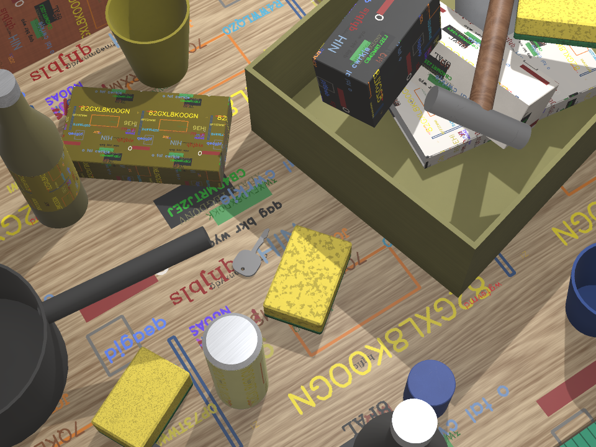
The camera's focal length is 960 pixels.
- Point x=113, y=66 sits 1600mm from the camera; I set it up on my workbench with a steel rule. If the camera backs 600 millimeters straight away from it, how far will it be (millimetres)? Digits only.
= 2200
